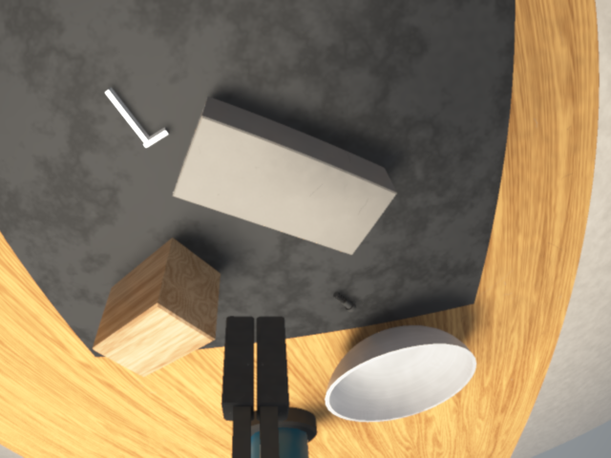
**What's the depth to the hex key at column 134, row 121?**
about 192mm

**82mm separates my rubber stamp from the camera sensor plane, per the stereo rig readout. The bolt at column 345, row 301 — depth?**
about 295mm

